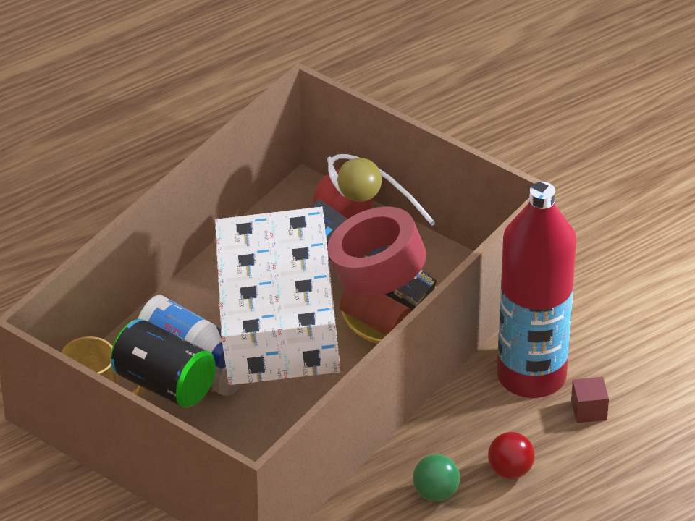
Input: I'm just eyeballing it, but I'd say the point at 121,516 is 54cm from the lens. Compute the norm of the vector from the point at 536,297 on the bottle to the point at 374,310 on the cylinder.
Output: 24cm.
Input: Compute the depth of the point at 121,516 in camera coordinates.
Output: 363cm.
